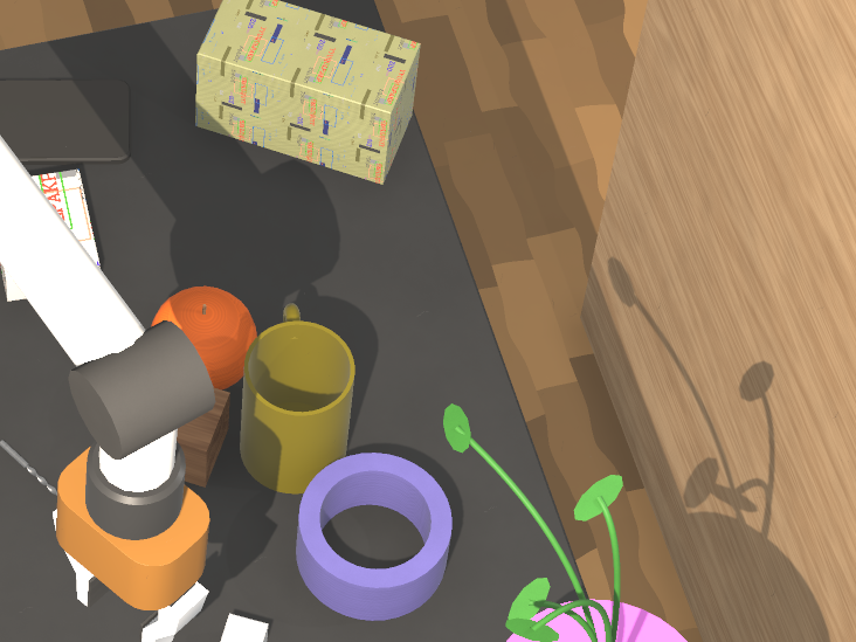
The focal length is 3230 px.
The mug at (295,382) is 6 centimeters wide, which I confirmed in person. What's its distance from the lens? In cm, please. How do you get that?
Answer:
Physical span = 6.0 cm (given)
Edge pixels: (243, 394), (351, 403)
Apparent span = √((351 − 243)² + (403 − 394)²) = 108 px
Distance = focal length × physical span ÷ apparent span = 3230 × 6.0 ÷ 108 = 179.4 cm
